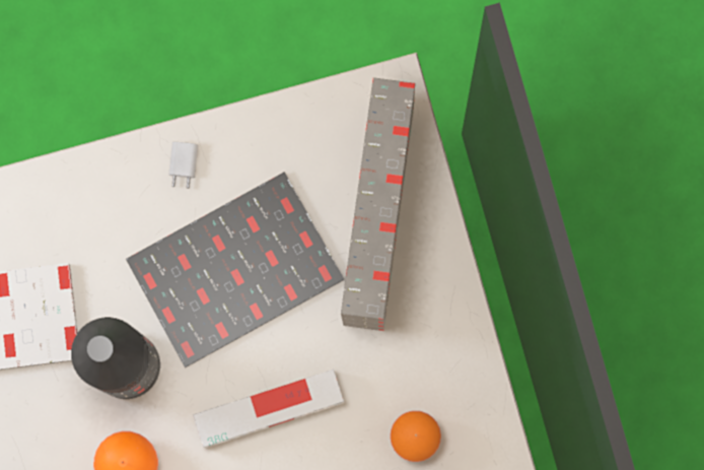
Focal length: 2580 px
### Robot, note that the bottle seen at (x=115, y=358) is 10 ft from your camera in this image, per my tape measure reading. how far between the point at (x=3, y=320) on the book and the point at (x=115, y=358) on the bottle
1 ft.

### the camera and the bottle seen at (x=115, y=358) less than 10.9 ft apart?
Yes.

